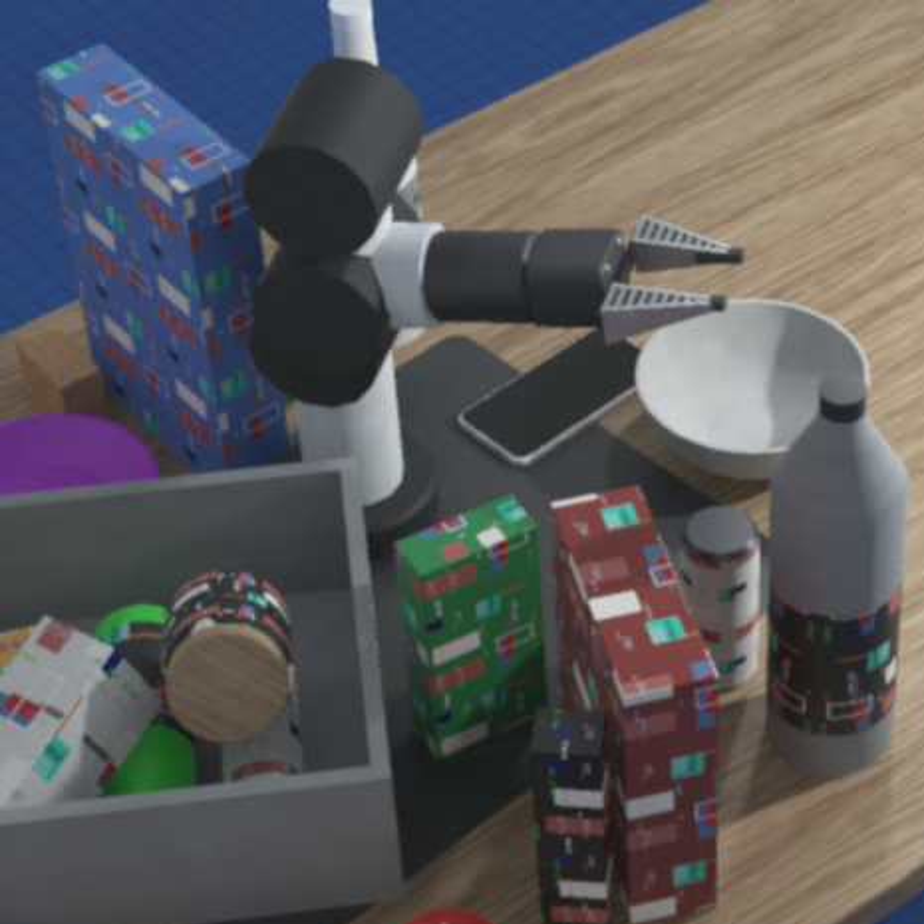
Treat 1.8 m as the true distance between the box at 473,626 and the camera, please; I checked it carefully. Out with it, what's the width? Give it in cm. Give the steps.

Depth ≈ 180.0 cm (from the question)
Opposite edges: (405, 636), (541, 621)
Apparent span = √((541 - 405)² + (636 - 621)²) = 137 px
Focal length ≈ 2870 px
True span = depth · apparent span / focal length = 180.0 · 137 / 2870 = 8.6 cm
